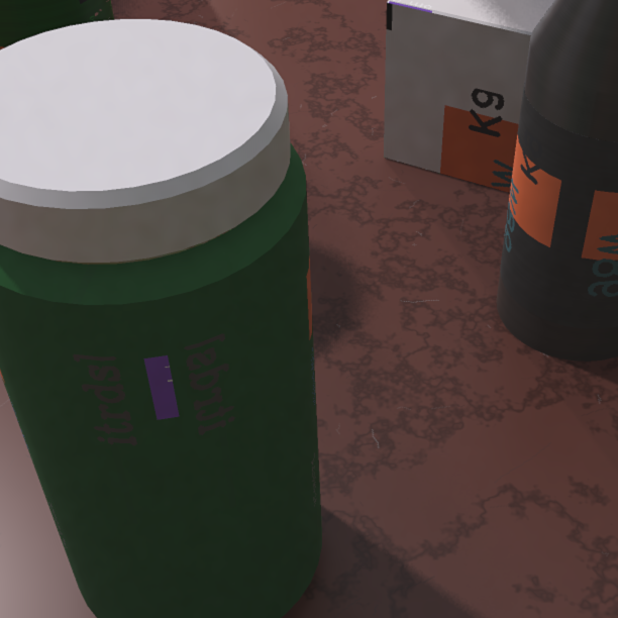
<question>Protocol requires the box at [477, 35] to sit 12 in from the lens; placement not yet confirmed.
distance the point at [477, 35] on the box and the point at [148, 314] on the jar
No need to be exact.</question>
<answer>Around 9 in</answer>
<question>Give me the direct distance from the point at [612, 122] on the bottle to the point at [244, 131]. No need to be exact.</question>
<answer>Around 5 in</answer>
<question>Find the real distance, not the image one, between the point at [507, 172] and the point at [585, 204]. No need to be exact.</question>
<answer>Around 4 in</answer>
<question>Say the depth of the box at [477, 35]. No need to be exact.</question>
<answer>Around 14 in</answer>
